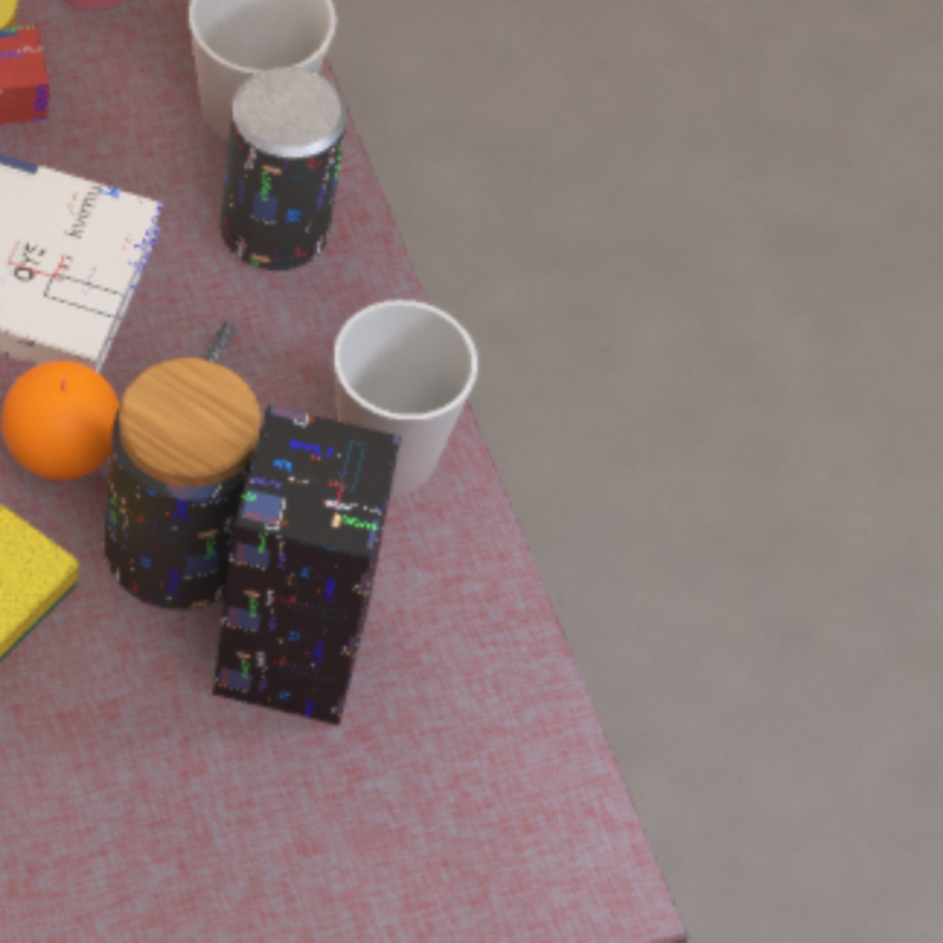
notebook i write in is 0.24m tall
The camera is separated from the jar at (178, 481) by 2.03m.
